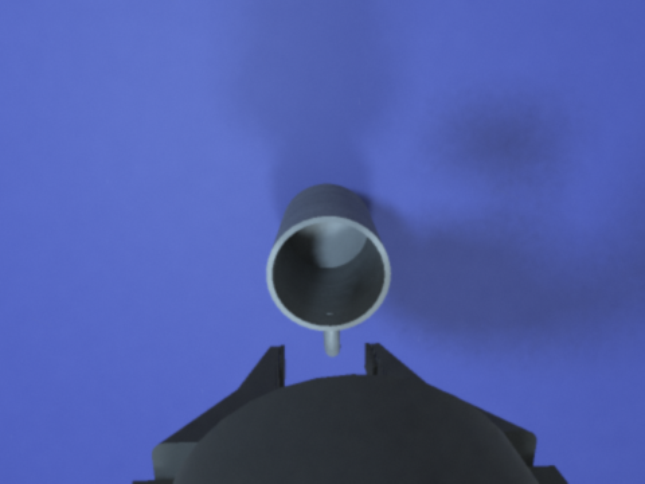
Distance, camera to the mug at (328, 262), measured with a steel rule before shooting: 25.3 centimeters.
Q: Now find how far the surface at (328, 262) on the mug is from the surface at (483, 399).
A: 14.6 centimeters.
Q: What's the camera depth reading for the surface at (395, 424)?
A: 5.3 centimeters.
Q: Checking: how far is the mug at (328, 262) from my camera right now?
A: 25.3 centimeters.
